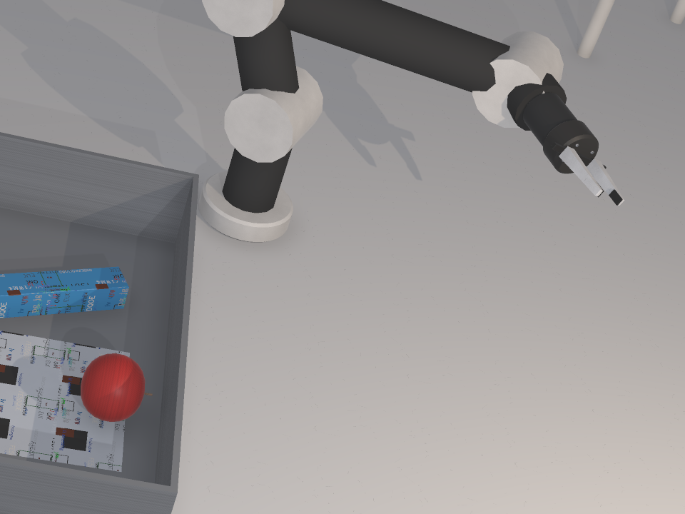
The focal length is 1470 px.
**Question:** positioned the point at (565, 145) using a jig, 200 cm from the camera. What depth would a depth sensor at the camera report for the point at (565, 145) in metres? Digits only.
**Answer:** 2

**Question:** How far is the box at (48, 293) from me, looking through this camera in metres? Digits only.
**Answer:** 1.86

